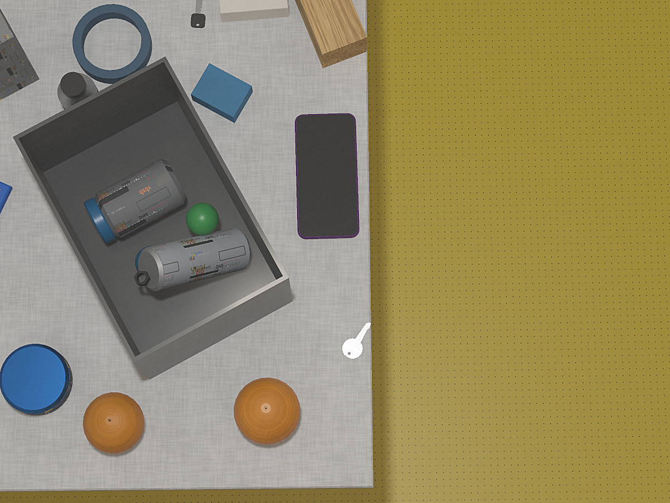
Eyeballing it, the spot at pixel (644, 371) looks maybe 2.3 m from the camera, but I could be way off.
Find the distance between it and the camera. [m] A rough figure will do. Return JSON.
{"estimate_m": 2.9}

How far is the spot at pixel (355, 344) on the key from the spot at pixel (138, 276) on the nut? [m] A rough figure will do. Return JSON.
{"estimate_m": 0.3}

